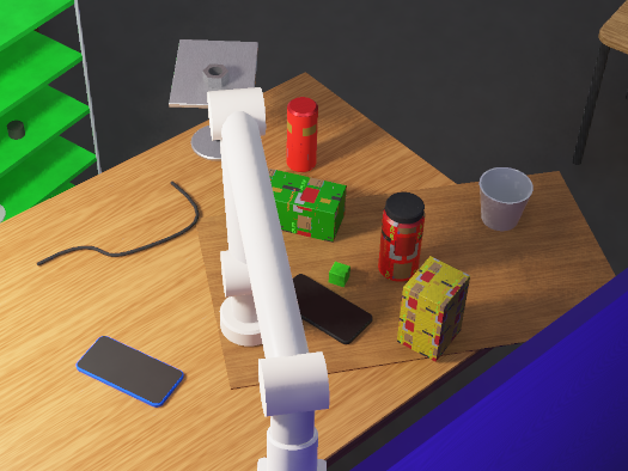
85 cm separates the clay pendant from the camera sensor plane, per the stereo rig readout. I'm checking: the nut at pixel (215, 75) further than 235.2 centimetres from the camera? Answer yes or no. No.
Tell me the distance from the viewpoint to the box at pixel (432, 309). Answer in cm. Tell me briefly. The box at pixel (432, 309) sits about 171.8 centimetres away.
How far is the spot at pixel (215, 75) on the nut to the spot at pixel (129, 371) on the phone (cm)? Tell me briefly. roughly 53.3 centimetres
